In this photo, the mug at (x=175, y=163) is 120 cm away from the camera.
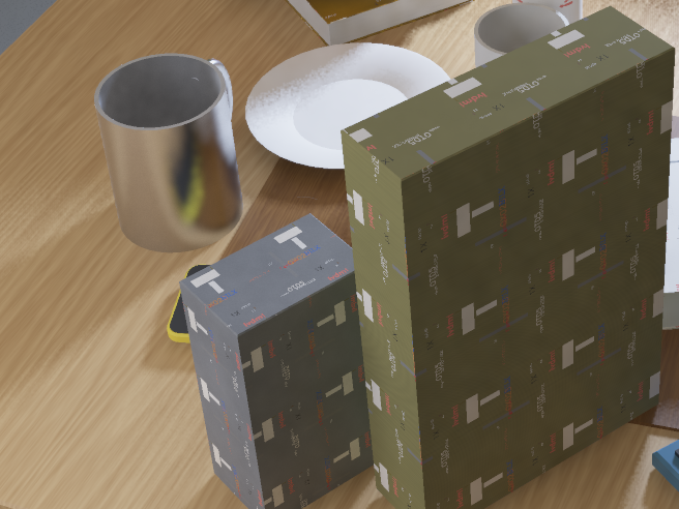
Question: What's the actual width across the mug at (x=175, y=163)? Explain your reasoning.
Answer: Distance ≈ 120.0 cm (given)
Edges: (108, 165), (232, 140)
Size in the image = sqrt((232 - 108)^2 + (165 - 140)^2) = 126 px
Focal length ≈ 1790 px
Actual size = distance * size in the image / focal length = 120.0 * 126 / 1790 = 8.4 cm
